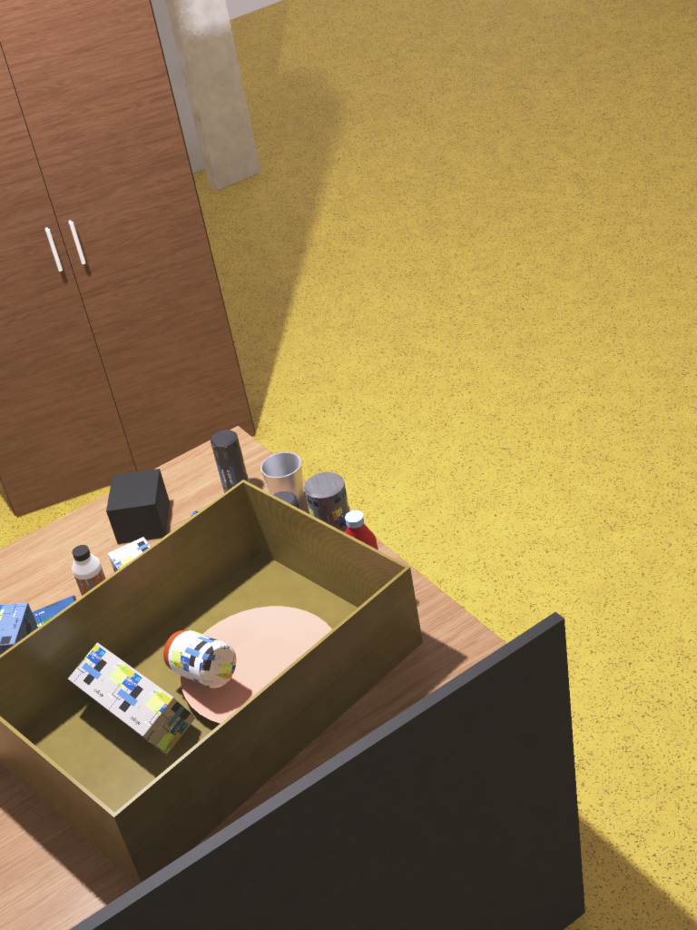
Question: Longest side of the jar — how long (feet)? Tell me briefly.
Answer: About 0.4ft, I think.

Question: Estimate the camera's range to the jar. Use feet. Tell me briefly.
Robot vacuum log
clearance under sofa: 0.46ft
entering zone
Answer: I'd estimate 6.7ft.

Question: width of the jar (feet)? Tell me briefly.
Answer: Around 0.2ft, I'd say.

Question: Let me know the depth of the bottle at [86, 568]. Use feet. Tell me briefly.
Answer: It's 7.5ft away.

